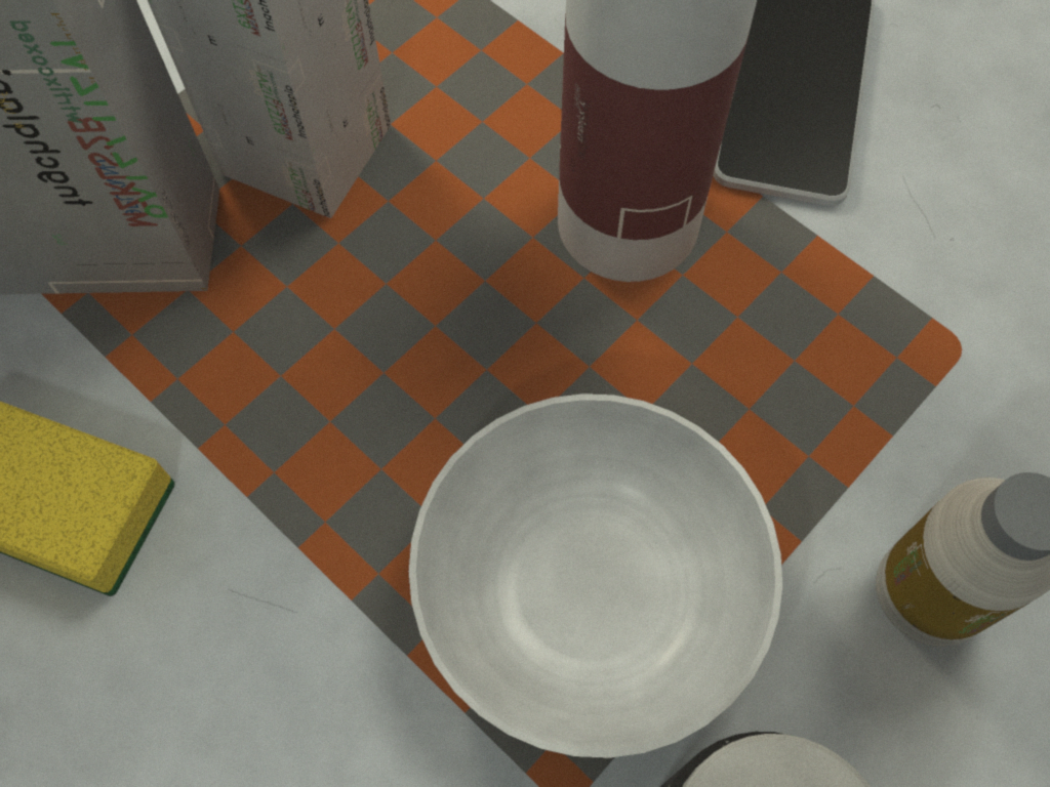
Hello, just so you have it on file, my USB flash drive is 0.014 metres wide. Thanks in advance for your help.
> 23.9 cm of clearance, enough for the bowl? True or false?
true
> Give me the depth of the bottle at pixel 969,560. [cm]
41.9 cm
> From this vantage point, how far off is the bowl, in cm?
50.4 cm
